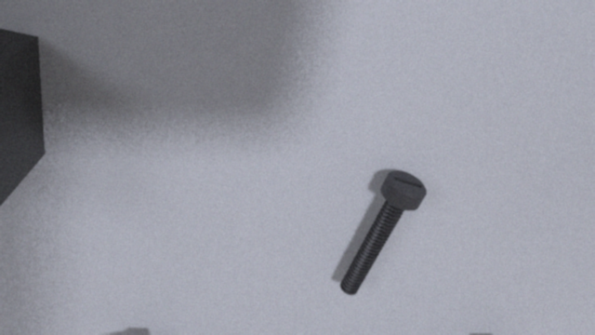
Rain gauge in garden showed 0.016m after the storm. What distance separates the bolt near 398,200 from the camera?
0.09m
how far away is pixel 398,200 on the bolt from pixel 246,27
0.038m
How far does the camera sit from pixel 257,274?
0.112m
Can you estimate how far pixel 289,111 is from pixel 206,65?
0.016m
